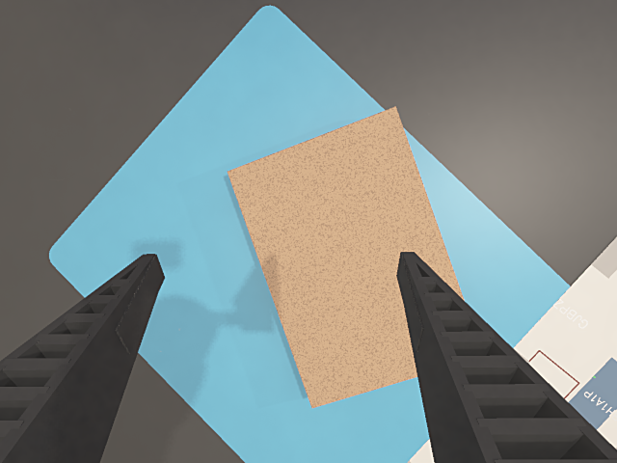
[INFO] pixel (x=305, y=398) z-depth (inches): 14
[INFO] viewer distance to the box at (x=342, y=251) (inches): 13
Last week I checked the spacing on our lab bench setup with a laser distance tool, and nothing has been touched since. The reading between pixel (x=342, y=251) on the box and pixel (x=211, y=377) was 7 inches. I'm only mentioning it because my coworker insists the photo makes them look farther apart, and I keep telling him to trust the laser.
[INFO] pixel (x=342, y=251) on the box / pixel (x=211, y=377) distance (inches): 7
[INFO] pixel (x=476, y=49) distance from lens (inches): 12
